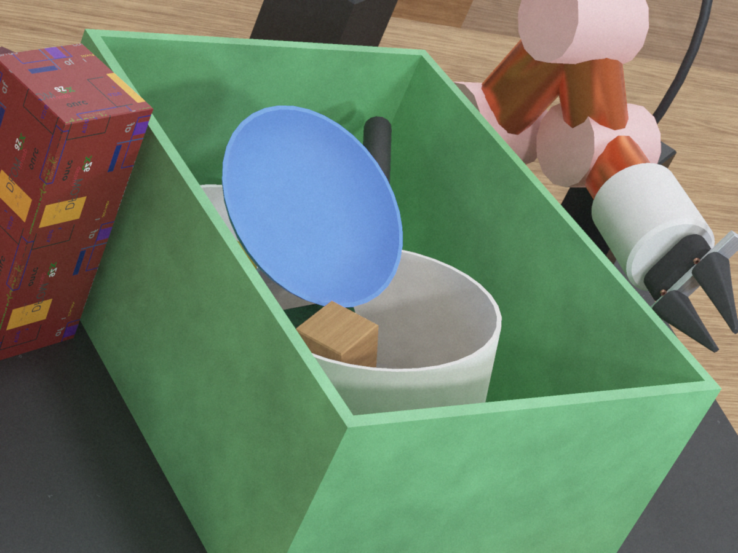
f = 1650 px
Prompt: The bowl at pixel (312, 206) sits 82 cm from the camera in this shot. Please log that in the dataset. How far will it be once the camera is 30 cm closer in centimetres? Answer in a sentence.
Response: Going by the figure you gave, it's 52 cm.

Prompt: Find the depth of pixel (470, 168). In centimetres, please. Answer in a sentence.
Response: The camera is 91 cm from pixel (470, 168).

